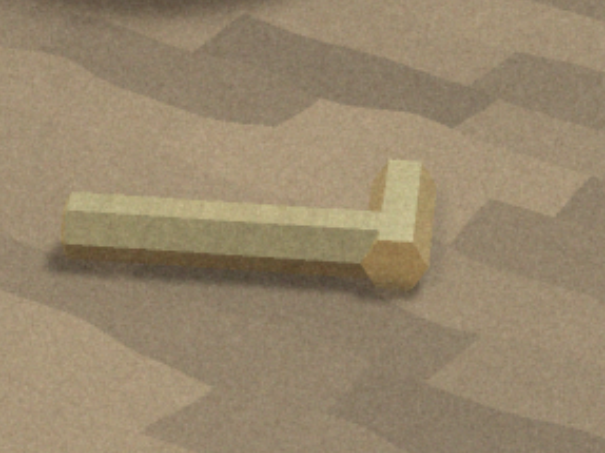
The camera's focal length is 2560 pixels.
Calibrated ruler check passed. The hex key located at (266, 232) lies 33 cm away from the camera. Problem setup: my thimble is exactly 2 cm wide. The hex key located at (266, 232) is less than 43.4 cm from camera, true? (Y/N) Y.
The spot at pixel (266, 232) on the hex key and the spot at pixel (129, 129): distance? 4.2 cm.
